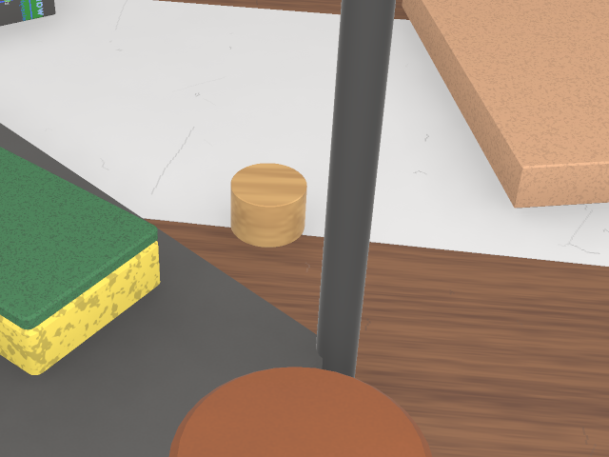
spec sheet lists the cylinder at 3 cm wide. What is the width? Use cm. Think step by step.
Real size = 3.0 cm, as given
Answer: 3.0 cm
